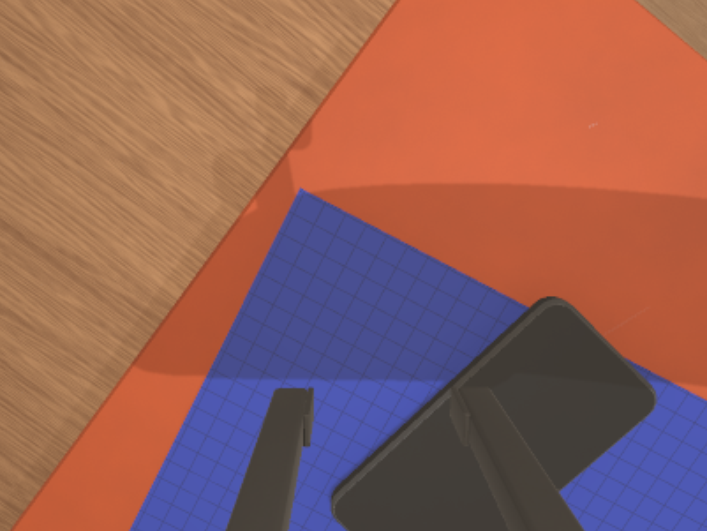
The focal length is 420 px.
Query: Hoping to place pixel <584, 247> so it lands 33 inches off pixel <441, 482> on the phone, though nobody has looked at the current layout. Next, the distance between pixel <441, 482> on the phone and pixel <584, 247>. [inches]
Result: Approximately 4.9 inches.
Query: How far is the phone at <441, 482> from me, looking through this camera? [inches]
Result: Approximately 7.7 inches.
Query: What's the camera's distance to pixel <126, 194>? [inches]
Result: Approximately 41.2 inches.
